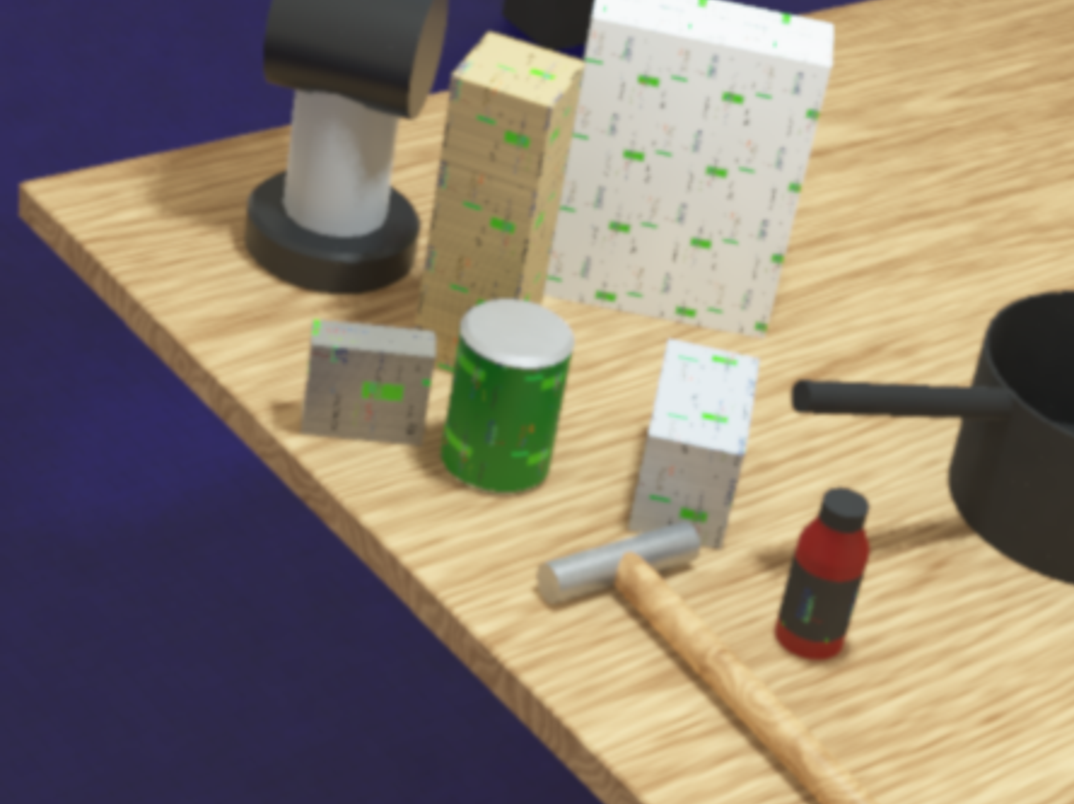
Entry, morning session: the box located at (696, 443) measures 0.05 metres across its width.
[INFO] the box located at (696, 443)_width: 0.05 metres
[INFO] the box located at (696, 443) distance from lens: 1.36 metres
